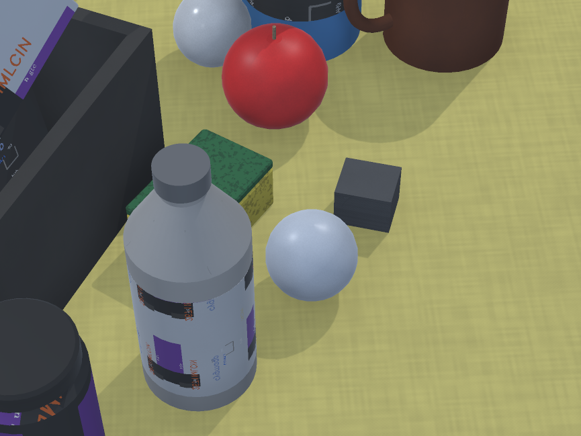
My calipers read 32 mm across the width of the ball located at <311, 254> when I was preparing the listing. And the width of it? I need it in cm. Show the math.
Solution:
Actual size ≈ 3.2 cm (your figure)
No estimate is needed, so the answer is 3.2 cm.
